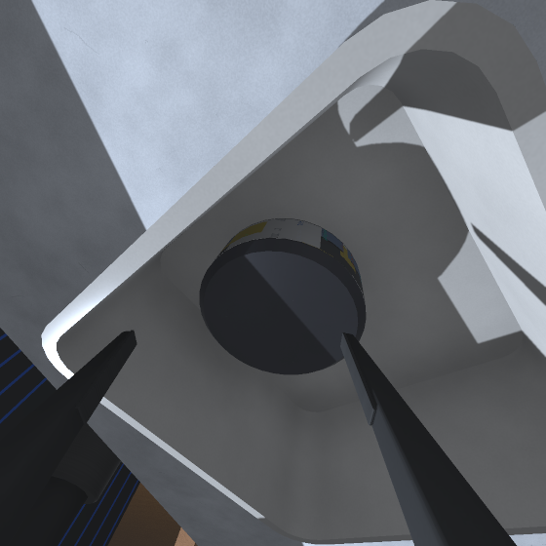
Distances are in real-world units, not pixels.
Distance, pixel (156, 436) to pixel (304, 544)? 15.4 in
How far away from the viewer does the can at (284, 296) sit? 5.1 in
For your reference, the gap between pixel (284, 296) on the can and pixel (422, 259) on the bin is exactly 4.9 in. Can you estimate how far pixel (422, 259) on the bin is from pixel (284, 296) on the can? 4.9 in
